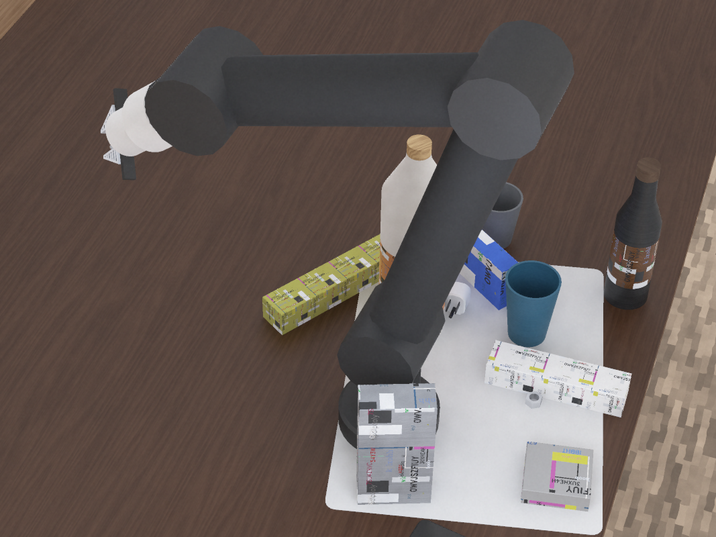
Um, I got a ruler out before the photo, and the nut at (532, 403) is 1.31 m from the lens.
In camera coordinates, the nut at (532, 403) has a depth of 1.31 m.
